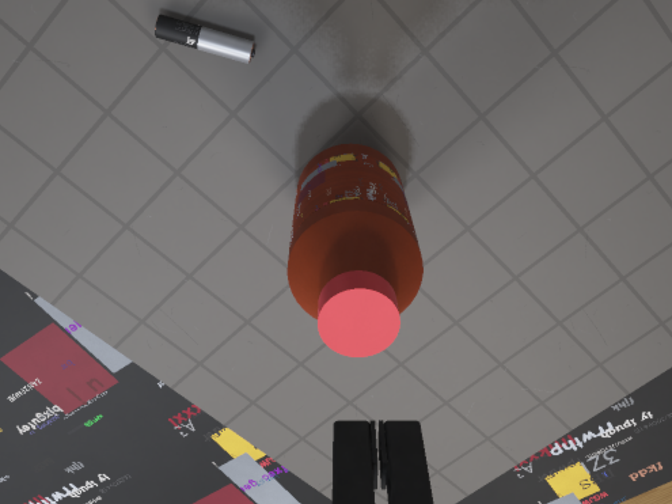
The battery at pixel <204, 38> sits 28.6 cm from the camera.
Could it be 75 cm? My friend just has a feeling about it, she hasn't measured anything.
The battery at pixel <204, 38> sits 28.6 cm from the camera.
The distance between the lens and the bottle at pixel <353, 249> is 23.6 cm.
